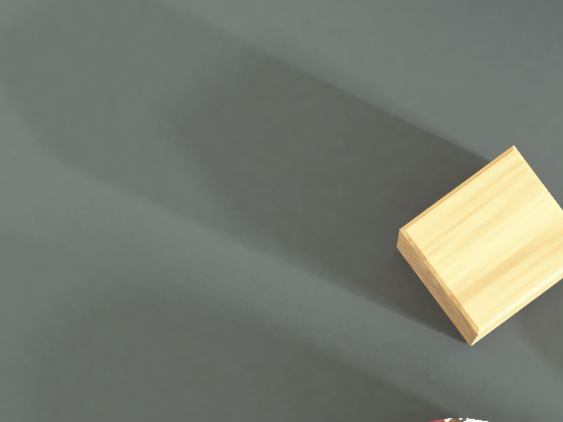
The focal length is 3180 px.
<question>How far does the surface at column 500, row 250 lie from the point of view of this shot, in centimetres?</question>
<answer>110.8</answer>
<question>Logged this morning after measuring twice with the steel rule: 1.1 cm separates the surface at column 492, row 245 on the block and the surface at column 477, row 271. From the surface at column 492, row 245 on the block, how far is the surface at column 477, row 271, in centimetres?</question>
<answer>1.1</answer>
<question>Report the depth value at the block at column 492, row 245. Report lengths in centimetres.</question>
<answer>114.5</answer>
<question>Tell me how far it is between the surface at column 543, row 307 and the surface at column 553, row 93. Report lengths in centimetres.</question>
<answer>8.3</answer>
